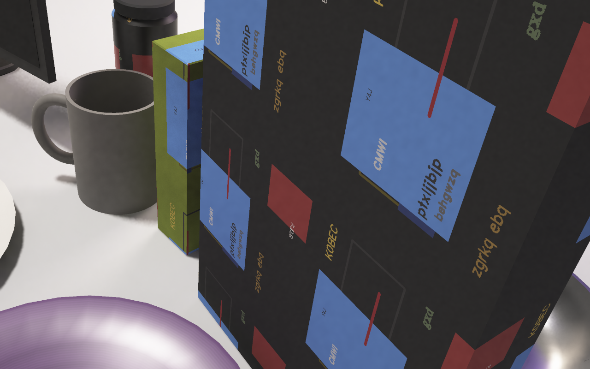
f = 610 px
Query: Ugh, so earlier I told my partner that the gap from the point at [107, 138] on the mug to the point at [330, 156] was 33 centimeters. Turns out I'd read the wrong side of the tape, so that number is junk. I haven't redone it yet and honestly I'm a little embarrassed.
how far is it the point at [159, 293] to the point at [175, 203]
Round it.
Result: Around 7 centimeters.
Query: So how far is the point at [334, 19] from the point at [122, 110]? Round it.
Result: Around 34 centimeters.
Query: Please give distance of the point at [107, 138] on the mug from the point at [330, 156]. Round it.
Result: Around 26 centimeters.
